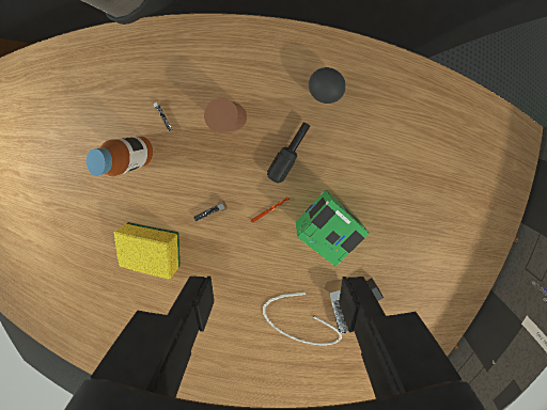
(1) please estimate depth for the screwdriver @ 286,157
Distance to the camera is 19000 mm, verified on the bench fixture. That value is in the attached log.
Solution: That 19000 mm doesn't fit this picture. I'd estimate 283 mm.
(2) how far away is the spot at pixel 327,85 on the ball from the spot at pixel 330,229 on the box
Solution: Around 158 mm, point to point.
